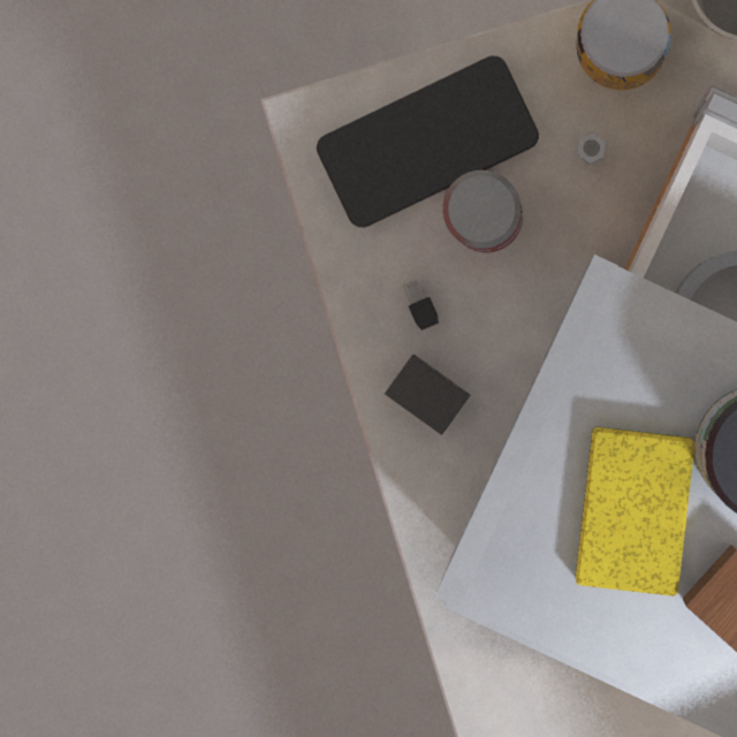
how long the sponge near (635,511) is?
~0.09 metres
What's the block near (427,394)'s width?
~0.03 metres
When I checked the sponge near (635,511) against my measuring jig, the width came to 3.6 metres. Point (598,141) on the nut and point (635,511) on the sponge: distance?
~0.43 metres
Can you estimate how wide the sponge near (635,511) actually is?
It looks closer to 0.06 metres, so I'd double-check that 3.6 metres.
